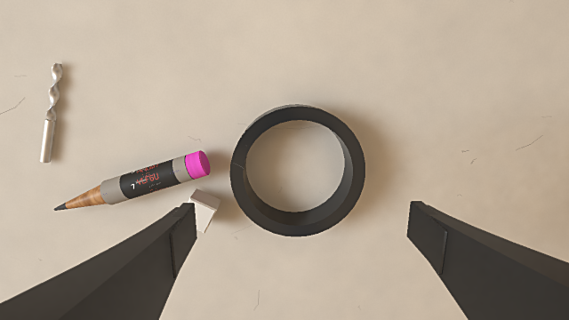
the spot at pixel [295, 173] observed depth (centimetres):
22.8
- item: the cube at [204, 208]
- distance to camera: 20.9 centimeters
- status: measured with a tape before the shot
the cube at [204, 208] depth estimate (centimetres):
20.9
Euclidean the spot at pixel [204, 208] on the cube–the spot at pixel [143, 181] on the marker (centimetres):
4.5
